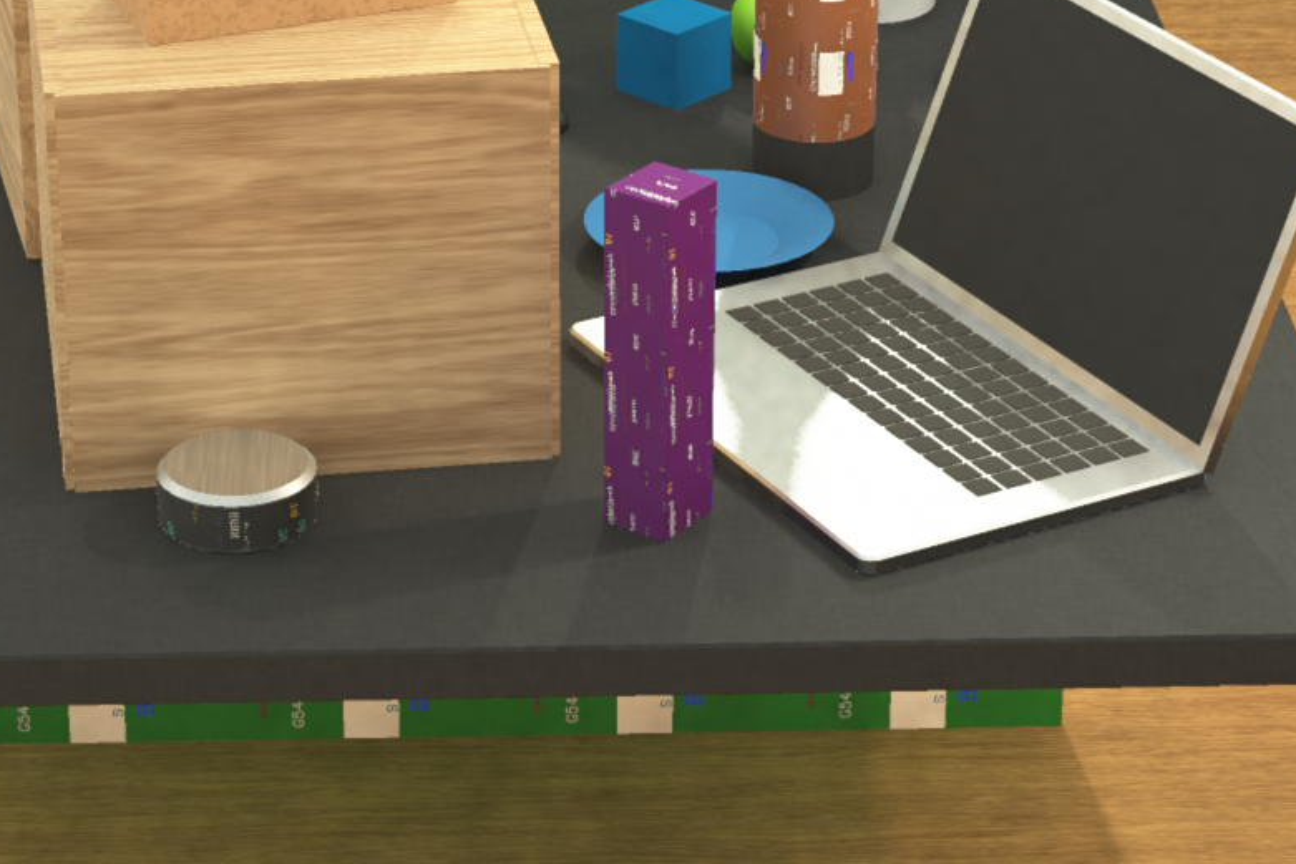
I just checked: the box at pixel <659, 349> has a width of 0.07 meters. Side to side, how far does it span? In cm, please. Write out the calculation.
Physical size = 7.0 cm (your figure)
So the width is 7.0 cm.
